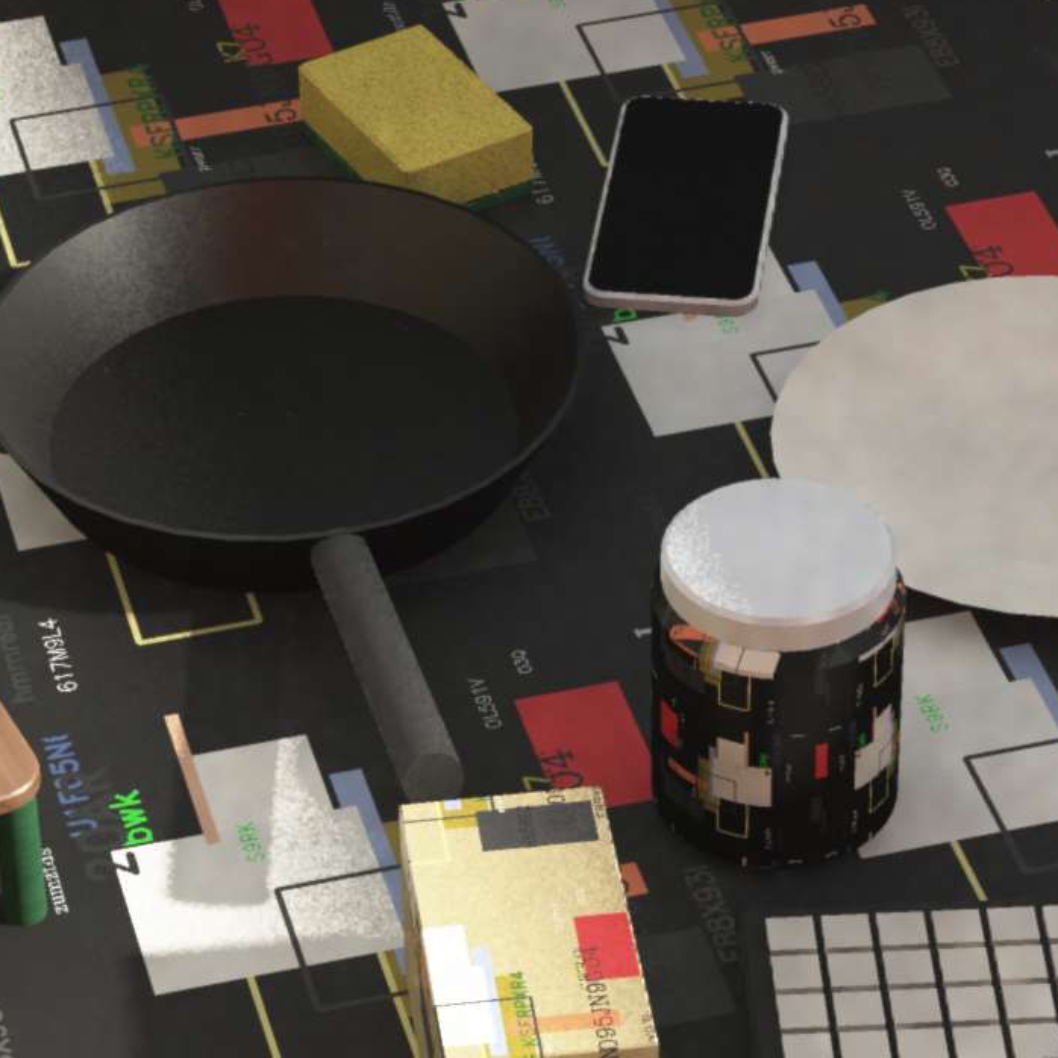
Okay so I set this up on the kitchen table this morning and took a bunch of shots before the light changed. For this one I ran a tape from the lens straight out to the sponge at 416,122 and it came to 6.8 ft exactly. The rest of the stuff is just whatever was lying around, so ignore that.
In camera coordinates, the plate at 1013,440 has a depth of 6.3 ft.
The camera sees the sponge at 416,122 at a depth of 6.8 ft.
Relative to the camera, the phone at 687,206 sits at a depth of 6.8 ft.
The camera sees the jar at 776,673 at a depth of 5.5 ft.
